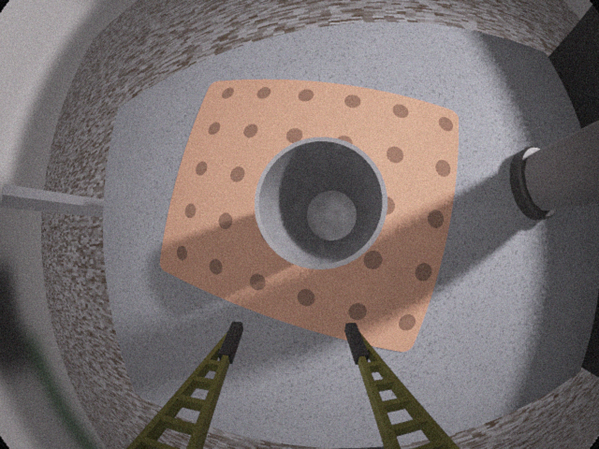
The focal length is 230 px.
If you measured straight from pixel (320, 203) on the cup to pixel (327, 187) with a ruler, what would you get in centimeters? ~1.9cm
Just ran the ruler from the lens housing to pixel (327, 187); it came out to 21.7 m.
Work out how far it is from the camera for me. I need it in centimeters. That 21.7 m doesn't fit this picture. I'd estimate 21.7cm.
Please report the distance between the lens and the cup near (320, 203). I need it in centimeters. ~22.8cm
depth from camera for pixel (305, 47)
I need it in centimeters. ~24.8cm
